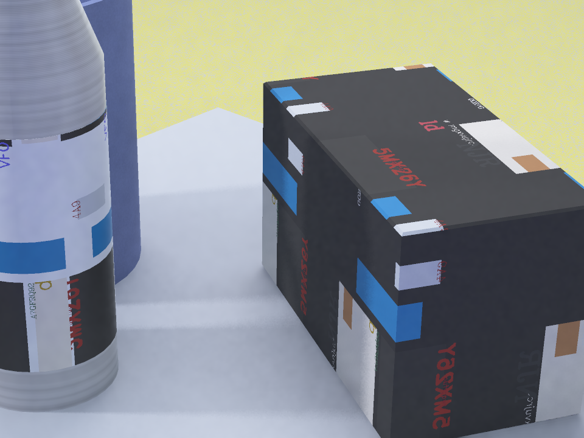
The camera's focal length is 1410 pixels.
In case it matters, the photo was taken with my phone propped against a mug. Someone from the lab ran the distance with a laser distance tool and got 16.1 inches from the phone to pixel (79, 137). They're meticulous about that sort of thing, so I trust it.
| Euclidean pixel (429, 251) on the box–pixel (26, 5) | 5.2 inches |
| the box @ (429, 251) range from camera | 15.7 inches |
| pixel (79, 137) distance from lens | 16.1 inches |
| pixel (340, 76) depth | 19.8 inches |
